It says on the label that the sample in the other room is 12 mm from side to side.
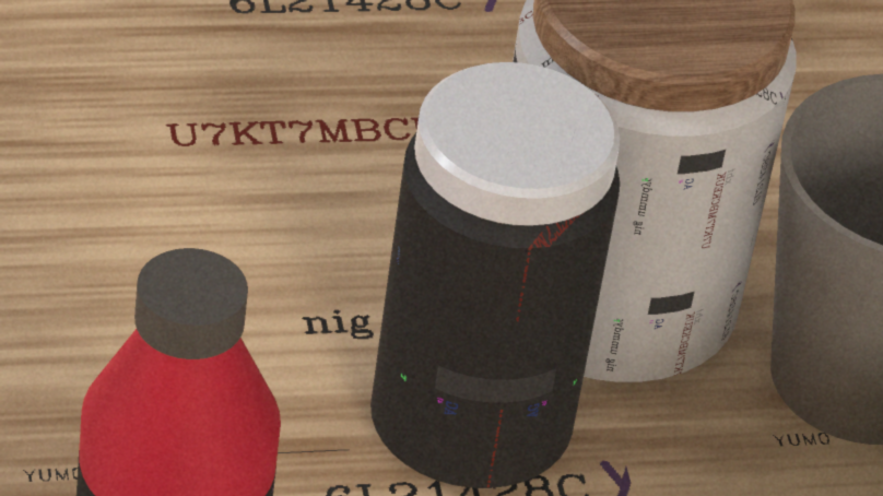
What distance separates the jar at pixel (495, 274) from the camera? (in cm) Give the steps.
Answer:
Physical size ≈ 6.5 cm
Edge pixels: (391, 259), (599, 291)
Size in pixels = √((599 − 391)² + (291 − 259)²) = 210 px
Focal length ≈ 3620 px
Distance = focal length × physical size / size in pixels = 3620 × 6.5 / 210 = 112.0 cm
